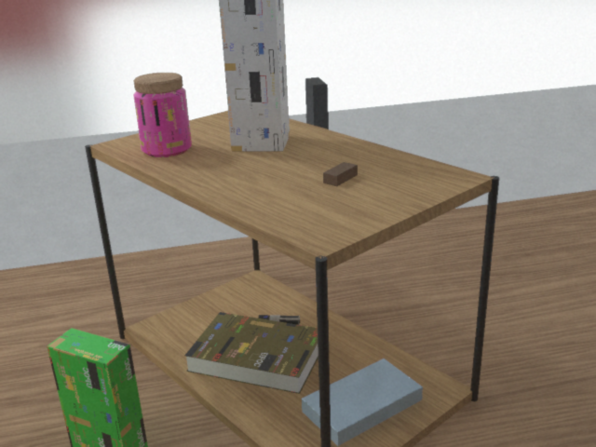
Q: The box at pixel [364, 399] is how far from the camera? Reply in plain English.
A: 85.4 centimetres, roughly.
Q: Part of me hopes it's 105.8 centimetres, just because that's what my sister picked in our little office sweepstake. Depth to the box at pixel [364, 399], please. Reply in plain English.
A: I'd say 85.4 centimetres.
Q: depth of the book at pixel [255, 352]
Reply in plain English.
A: It's about 94.7 centimetres away.
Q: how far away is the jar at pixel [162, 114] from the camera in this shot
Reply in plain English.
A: It's roughly 84.4 centimetres from the lens.
